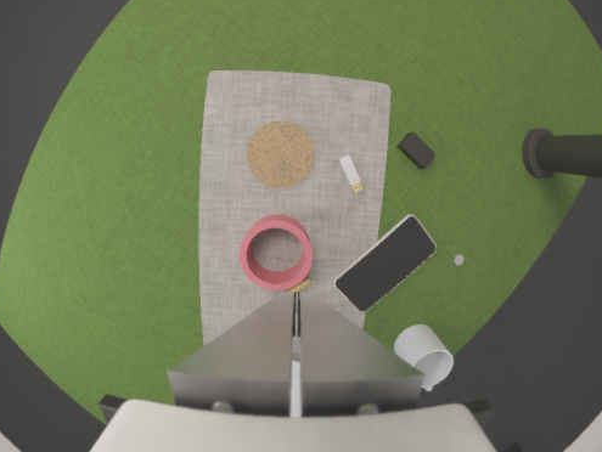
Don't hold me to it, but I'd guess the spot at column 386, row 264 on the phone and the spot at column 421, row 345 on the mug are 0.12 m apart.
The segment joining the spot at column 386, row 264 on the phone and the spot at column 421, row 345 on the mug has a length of 0.14 m.
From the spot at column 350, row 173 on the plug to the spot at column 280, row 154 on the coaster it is 0.1 m.
